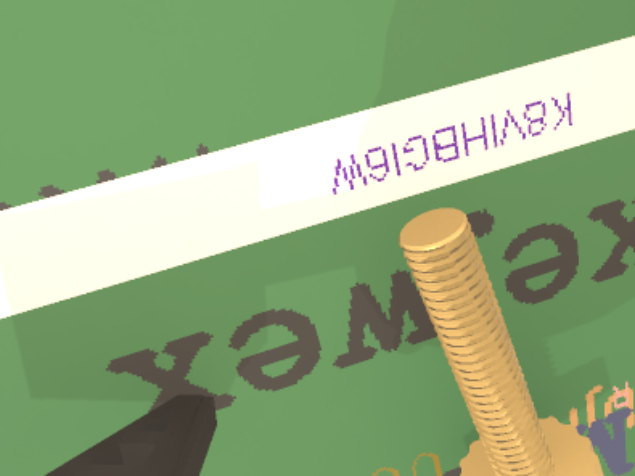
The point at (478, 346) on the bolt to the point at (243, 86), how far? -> 4.8 centimetres
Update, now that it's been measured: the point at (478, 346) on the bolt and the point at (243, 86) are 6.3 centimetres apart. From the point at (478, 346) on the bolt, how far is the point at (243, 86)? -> 6.3 centimetres
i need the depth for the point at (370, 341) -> 14.5 centimetres
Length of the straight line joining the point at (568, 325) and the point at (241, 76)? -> 9.3 centimetres
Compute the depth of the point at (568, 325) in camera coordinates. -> 15.5 centimetres
